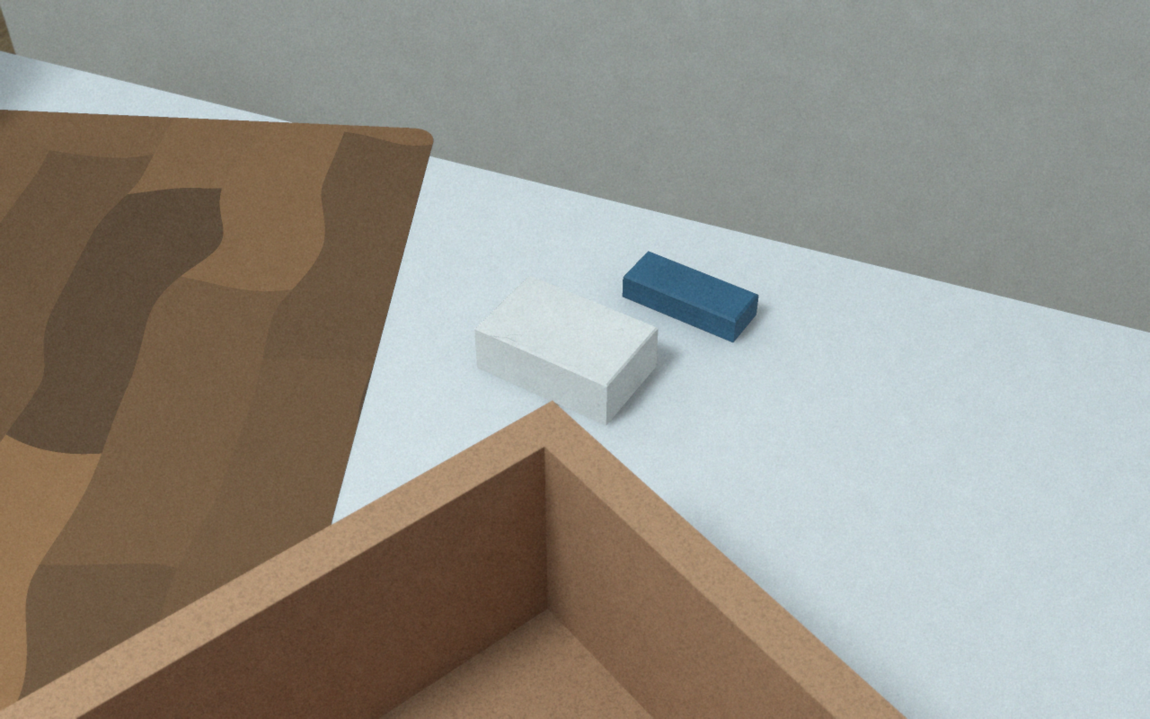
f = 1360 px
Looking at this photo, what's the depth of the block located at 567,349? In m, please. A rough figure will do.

0.47 m

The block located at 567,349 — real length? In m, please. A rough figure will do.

0.06 m

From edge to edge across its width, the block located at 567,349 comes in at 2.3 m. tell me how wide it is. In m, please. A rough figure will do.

About 0.04 m, going by the photo. Is 2.3 m a typo?

